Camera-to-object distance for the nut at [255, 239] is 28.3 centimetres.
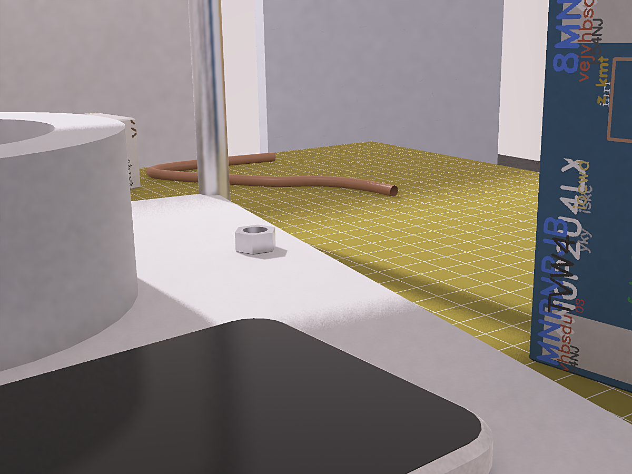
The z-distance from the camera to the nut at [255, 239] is 28.3 centimetres.
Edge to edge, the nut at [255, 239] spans 1.4 centimetres.
